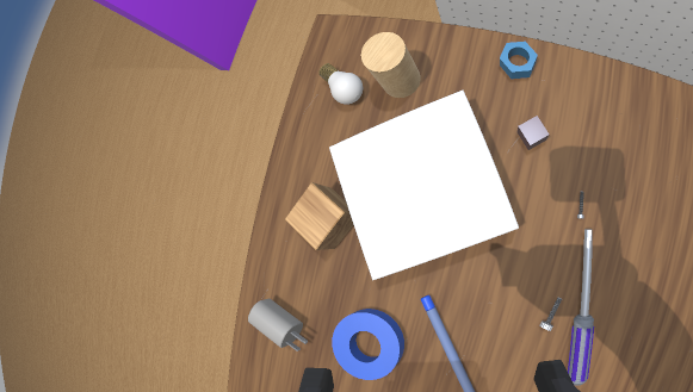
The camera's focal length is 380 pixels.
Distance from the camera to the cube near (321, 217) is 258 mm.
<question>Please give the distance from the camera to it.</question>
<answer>258 mm</answer>
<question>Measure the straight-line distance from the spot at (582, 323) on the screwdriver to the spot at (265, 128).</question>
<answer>1045 mm</answer>
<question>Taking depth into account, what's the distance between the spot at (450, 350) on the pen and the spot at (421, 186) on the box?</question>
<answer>117 mm</answer>
